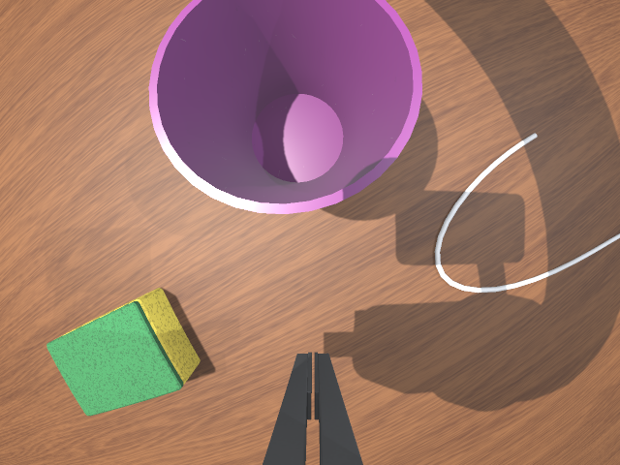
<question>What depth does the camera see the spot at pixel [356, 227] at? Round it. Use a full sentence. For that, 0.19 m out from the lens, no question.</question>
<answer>The spot at pixel [356, 227] has a depth from the camera of 0.19 m.</answer>
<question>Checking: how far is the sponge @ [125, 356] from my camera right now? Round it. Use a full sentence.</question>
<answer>The depth of the sponge @ [125, 356] is 0.16 m.</answer>
